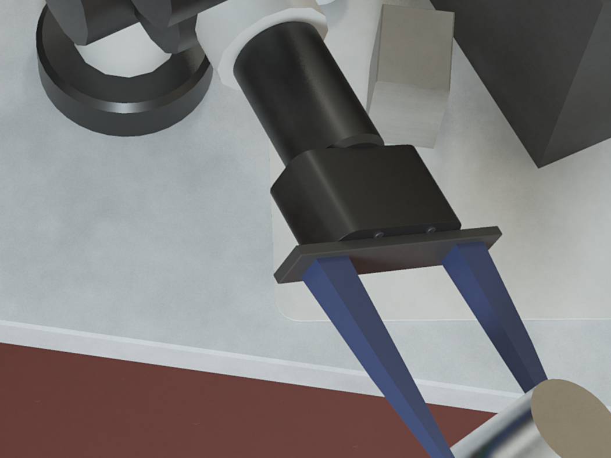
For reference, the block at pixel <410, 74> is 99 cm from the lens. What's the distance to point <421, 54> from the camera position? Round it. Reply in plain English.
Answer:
It's 100 cm away.
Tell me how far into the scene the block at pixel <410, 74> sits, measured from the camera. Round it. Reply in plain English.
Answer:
It's 99 cm, as stated.
